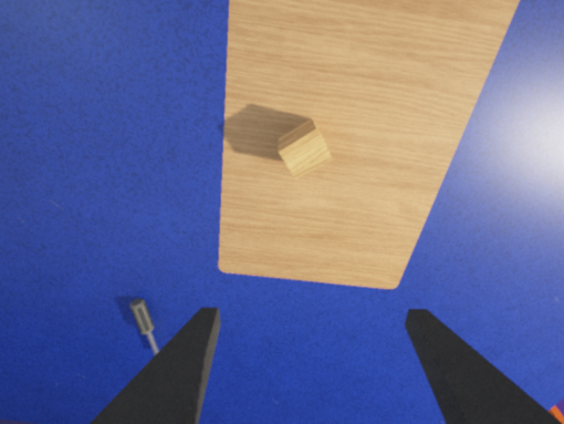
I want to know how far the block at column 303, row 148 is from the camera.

about 30.7 cm

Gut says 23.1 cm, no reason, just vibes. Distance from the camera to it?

about 30.7 cm

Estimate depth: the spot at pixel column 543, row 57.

about 31.1 cm

